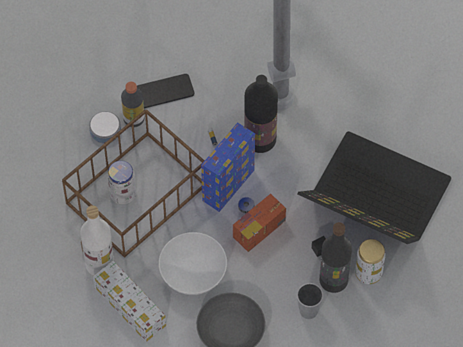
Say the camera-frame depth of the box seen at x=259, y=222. 16.5 ft
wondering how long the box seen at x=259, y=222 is 0.5 ft
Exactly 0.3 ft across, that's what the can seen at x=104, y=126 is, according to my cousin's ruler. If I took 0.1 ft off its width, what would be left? 0.2 ft
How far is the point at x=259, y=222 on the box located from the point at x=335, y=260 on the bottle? 1 ft
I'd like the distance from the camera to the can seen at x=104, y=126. 17.9 ft
